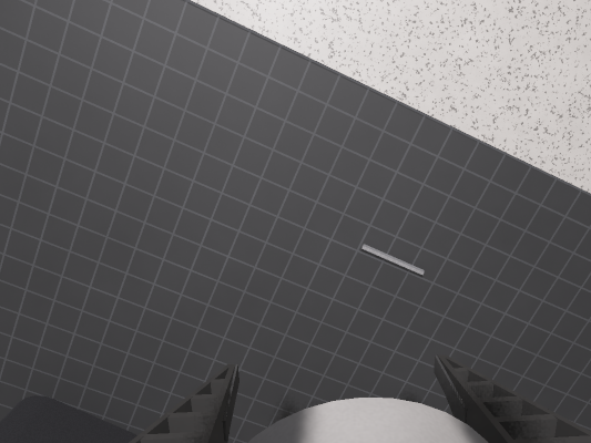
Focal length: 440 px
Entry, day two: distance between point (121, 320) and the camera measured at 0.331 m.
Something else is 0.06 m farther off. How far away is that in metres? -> 0.391 m
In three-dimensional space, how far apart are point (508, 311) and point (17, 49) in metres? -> 0.378 m
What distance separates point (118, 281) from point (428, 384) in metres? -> 0.248 m
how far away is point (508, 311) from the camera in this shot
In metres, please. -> 0.323 m
